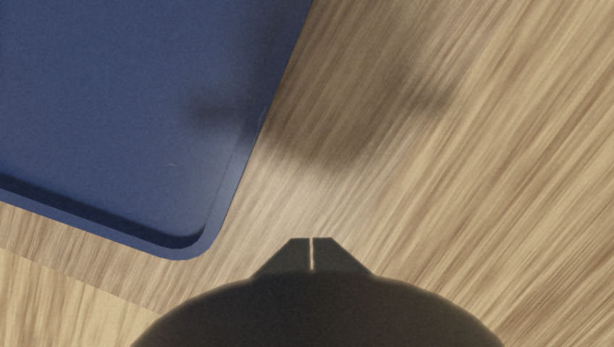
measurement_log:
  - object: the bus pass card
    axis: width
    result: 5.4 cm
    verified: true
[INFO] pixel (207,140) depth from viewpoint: 13.9 cm
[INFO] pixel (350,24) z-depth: 12.5 cm
